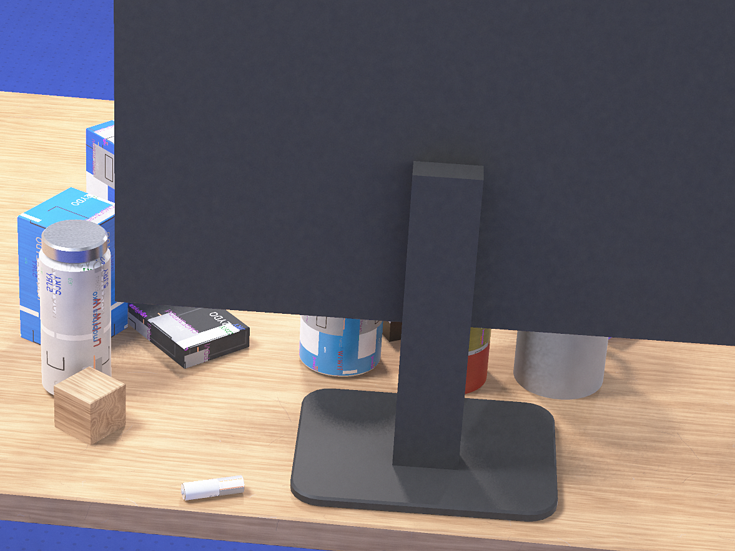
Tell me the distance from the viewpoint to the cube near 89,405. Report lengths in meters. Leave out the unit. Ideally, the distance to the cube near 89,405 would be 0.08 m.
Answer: 1.82
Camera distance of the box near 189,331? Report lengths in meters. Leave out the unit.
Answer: 1.97
